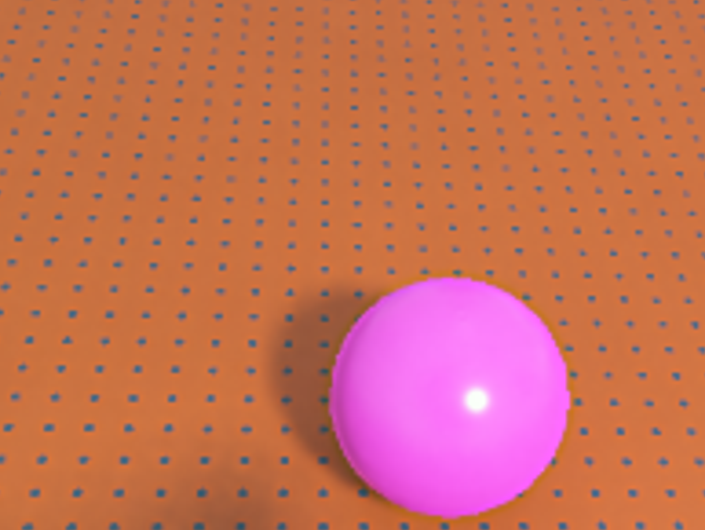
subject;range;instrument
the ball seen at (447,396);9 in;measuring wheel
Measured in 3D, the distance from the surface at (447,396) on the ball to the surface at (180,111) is 8 in.
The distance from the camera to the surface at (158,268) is 13 in.
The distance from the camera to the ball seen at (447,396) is 9 in.
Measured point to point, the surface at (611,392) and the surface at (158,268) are 6 in apart.
